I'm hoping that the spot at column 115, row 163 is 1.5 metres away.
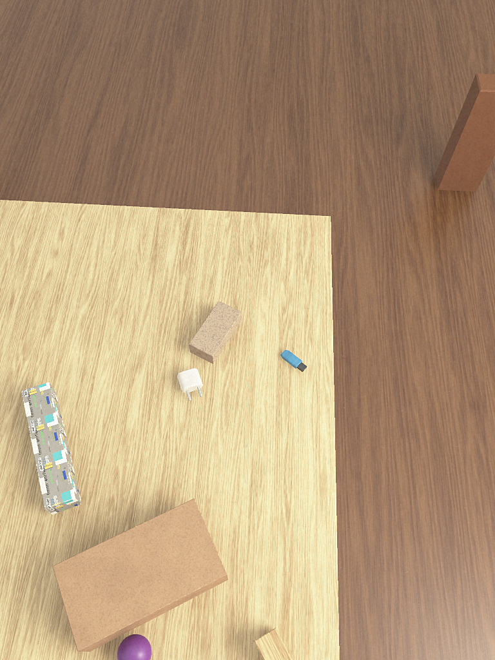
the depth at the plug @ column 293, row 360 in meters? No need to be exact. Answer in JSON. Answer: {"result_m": 0.95}
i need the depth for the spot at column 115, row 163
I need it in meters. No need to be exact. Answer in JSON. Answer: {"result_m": 2.12}
